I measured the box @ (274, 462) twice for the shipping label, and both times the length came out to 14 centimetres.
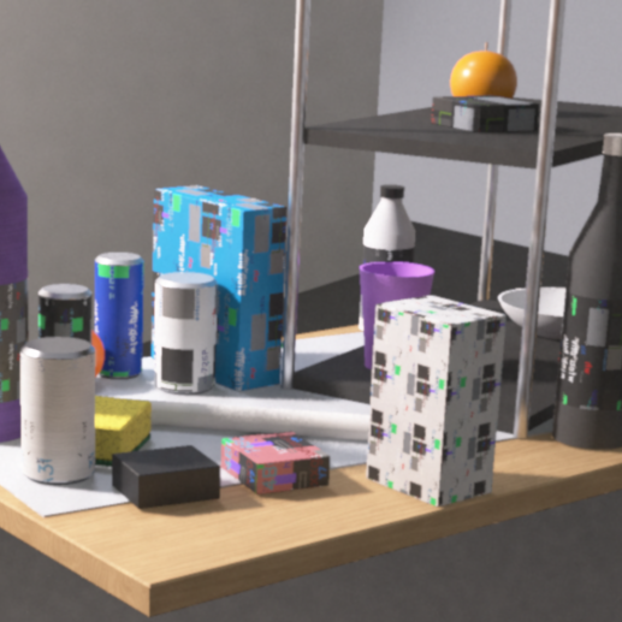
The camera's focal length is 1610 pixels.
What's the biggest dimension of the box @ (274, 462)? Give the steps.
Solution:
Real span ≈ 14.0 cm, as given
So the length is 14.0 cm.
